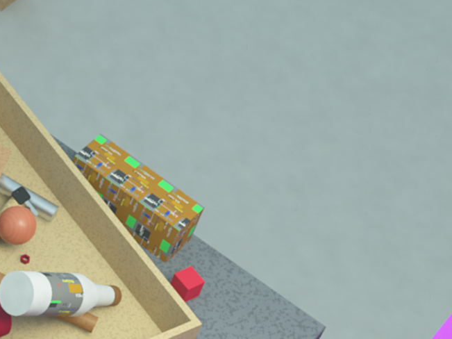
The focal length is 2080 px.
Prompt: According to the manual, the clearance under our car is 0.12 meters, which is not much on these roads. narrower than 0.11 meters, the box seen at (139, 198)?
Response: Yes

